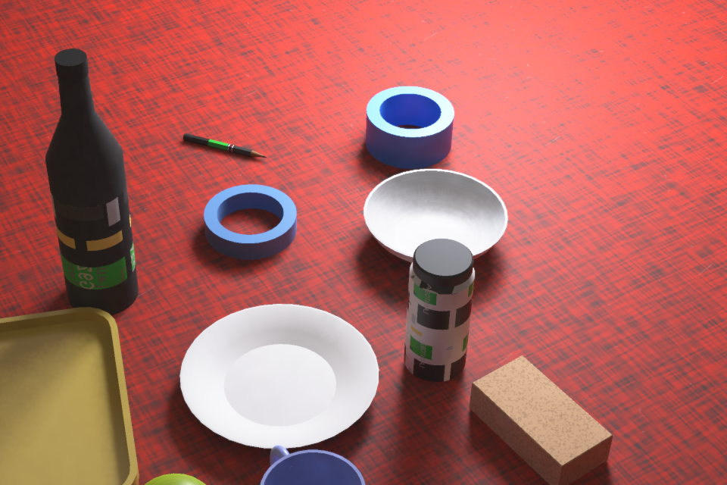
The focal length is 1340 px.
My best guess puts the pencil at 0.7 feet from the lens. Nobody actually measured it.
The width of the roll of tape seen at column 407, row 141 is 0.3 feet.
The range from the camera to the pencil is 5.4 feet.
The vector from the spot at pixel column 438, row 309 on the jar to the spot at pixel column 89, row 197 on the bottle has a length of 1.2 feet.
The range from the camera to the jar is 4.2 feet.
